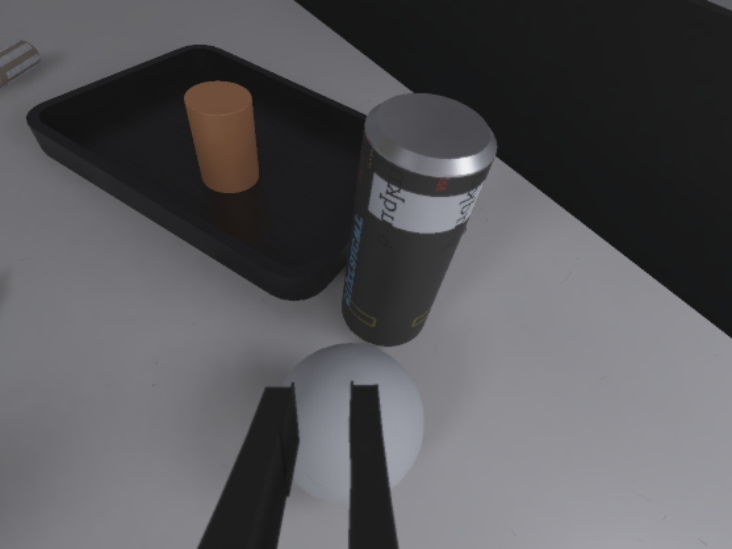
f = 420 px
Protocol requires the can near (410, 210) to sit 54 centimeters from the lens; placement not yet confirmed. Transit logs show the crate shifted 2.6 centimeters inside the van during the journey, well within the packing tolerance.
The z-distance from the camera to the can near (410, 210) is 16.4 centimeters.
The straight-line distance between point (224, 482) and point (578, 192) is 43.2 centimeters.
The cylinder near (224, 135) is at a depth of 27.6 centimeters.
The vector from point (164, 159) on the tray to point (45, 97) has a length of 13.9 centimeters.
